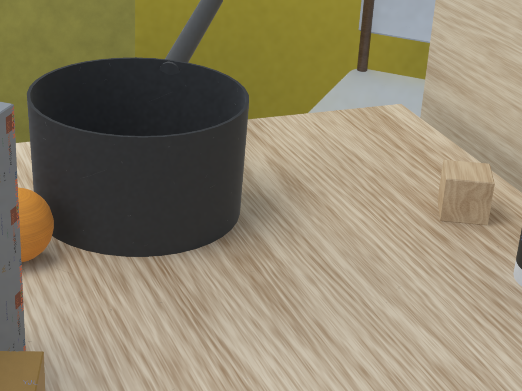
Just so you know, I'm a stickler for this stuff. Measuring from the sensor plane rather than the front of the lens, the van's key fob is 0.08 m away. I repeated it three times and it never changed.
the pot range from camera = 0.9 m
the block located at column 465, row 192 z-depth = 1.02 m
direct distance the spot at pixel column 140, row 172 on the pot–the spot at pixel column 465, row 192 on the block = 0.32 m
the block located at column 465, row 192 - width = 0.05 m
